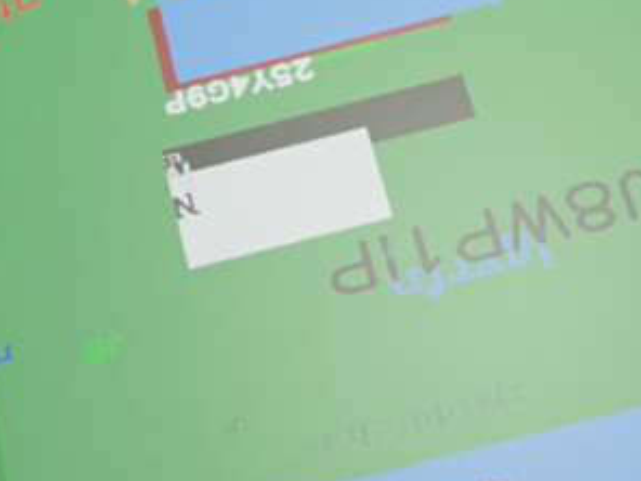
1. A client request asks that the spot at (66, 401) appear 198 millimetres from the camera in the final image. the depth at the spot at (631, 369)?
Around 463 millimetres
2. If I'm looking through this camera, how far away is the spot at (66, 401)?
Around 474 millimetres
